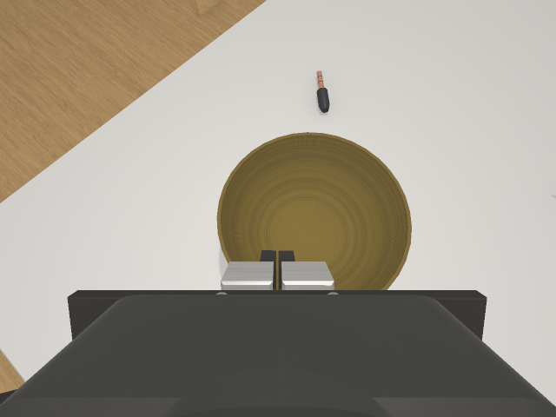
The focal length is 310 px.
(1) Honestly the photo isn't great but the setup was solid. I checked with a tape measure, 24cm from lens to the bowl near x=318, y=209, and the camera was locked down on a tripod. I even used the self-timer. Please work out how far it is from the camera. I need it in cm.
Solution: 24cm
